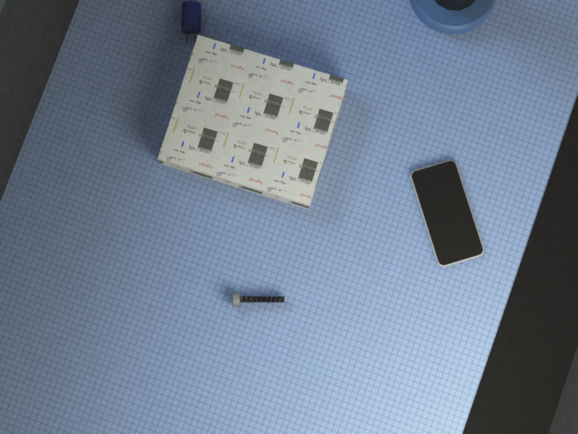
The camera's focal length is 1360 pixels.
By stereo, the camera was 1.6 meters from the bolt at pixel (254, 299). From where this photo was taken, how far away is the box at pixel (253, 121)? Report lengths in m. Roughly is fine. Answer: 1.6
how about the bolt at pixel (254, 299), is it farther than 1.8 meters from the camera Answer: nope
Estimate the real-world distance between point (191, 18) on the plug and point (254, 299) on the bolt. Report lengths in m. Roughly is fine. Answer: 0.3
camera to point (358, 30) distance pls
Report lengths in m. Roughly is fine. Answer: 1.7
